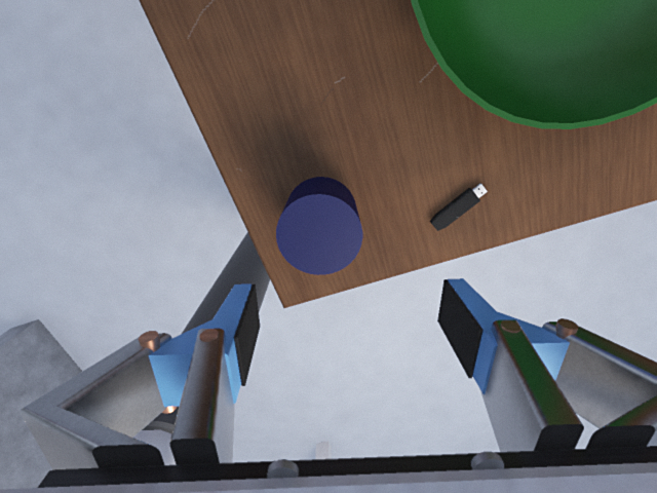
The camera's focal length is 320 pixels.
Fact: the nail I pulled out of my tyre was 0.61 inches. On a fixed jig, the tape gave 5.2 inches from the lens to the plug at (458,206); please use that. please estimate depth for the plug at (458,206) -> 5.2 inches
